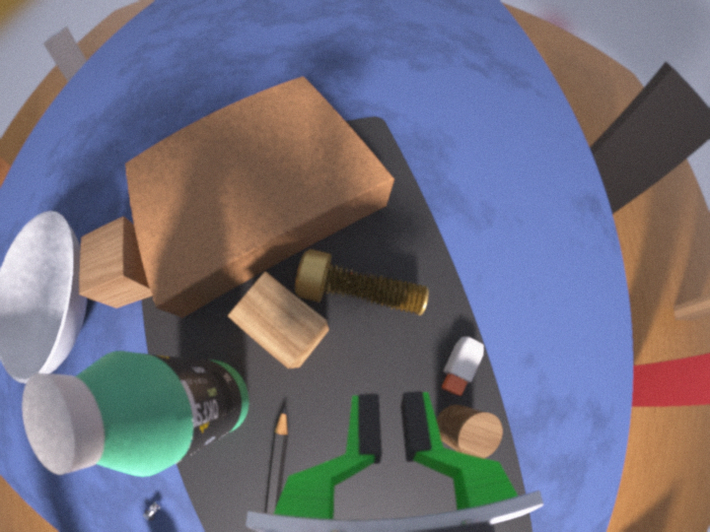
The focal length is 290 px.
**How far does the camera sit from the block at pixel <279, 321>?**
~0.145 m

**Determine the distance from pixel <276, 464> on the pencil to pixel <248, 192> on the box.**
~0.174 m

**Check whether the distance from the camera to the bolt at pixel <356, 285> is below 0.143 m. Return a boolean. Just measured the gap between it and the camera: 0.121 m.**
True

